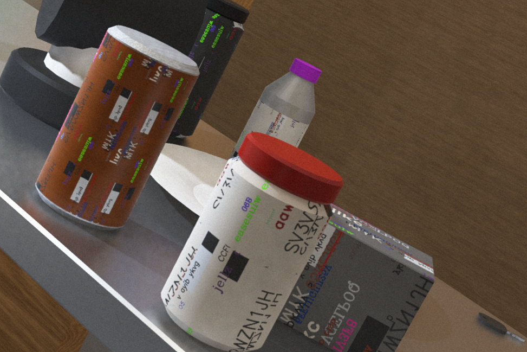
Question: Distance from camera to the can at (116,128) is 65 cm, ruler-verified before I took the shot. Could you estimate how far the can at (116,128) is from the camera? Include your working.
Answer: Distance from the camera = 65.0 cm (as stated)
There's nothing to calculate: the depth is 65.0 cm.
